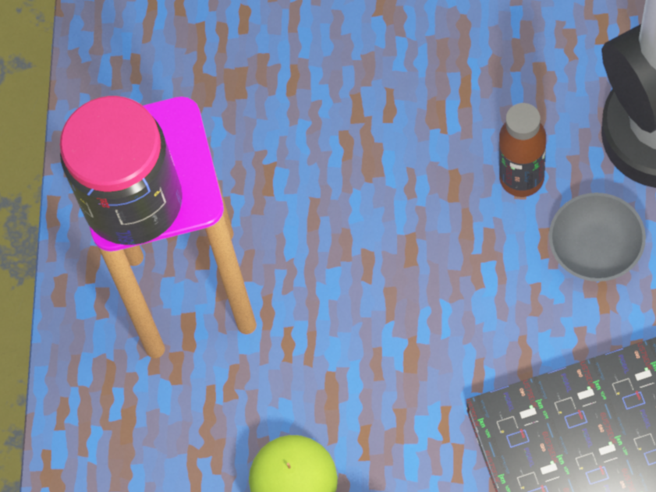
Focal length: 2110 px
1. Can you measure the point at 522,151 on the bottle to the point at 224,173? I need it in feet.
1 ft.
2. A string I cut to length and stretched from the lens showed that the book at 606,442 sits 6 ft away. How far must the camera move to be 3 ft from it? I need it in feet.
3 ft.
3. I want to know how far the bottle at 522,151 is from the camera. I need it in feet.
6 ft.
